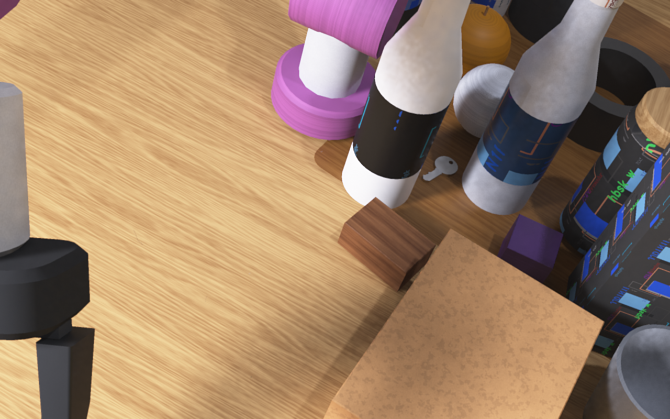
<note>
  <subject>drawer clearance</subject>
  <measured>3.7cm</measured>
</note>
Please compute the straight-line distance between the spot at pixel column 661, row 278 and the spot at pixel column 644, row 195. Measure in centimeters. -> 5.8
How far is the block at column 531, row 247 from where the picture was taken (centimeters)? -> 69.1
